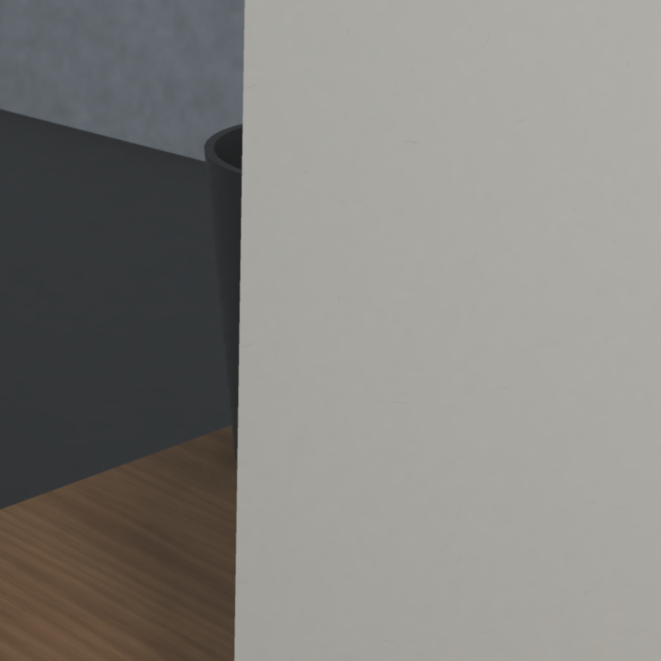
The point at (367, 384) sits 46 cm from the camera.
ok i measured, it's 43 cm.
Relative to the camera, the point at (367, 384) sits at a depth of 43 cm.
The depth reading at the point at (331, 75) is 41 cm.
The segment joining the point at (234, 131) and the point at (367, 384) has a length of 25 cm.
